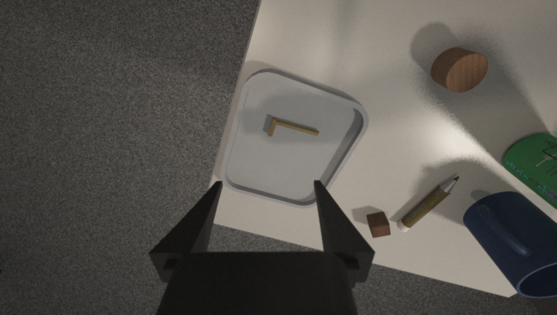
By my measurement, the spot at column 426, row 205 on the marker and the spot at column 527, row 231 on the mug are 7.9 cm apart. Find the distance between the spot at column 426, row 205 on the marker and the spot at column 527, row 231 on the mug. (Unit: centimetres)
7.9 centimeters
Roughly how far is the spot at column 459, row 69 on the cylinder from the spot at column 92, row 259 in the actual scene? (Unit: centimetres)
187.7 centimeters
